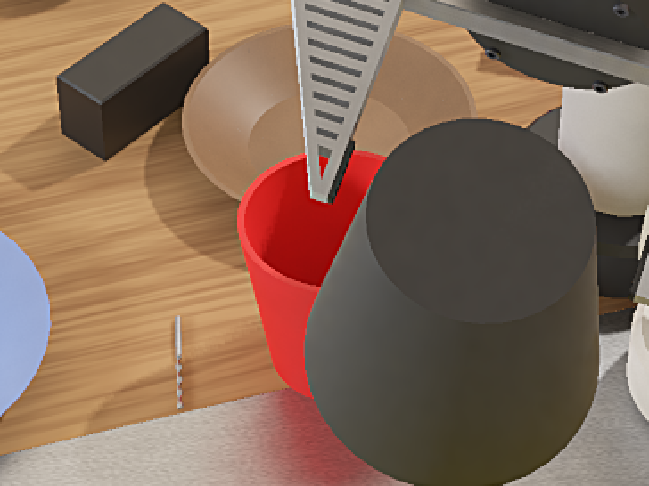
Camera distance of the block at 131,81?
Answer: about 123.5 cm
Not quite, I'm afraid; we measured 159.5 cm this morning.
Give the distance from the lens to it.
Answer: 159.5 cm
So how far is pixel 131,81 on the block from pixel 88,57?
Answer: about 3.5 cm
